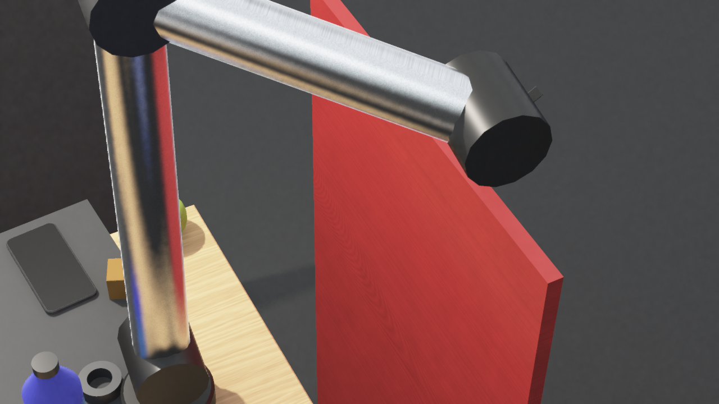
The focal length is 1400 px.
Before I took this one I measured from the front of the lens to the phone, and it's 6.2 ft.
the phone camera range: 6.2 ft
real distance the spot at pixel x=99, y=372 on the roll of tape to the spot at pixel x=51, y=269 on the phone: 0.6 ft
